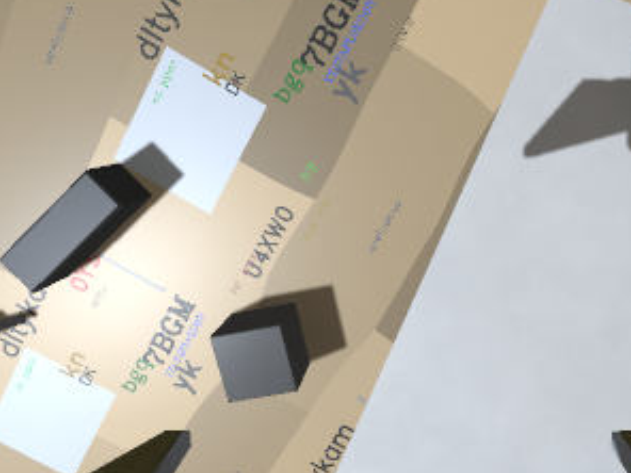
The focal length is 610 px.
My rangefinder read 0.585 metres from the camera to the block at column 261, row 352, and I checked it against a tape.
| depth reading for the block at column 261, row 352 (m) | 0.585 |
